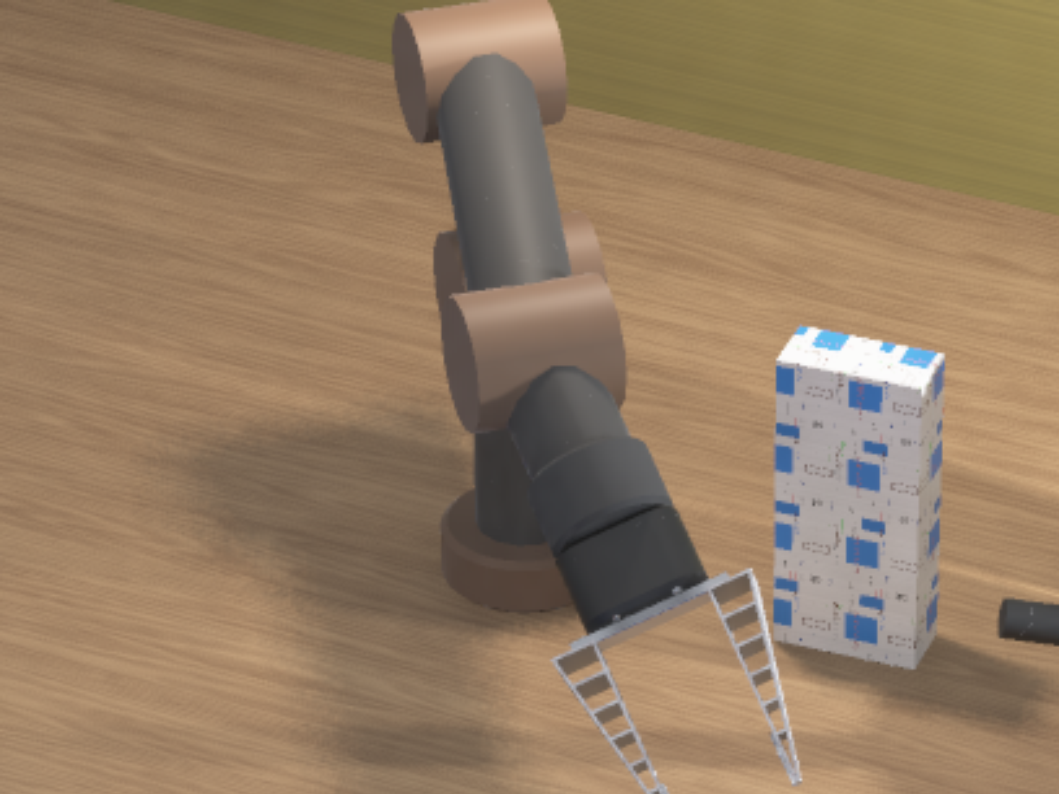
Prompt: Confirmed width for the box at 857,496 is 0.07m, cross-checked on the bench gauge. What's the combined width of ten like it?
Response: 0.7m.

